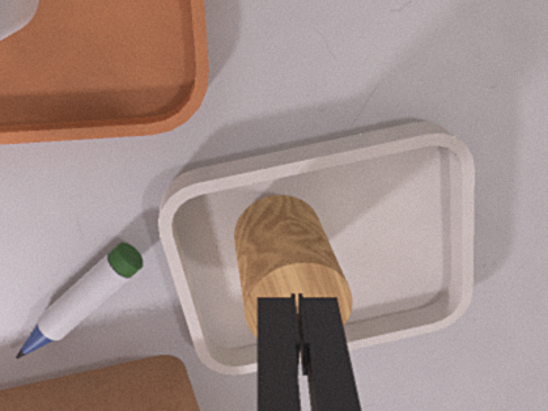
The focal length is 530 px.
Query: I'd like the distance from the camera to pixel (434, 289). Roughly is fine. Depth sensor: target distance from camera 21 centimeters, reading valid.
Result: 21 centimeters
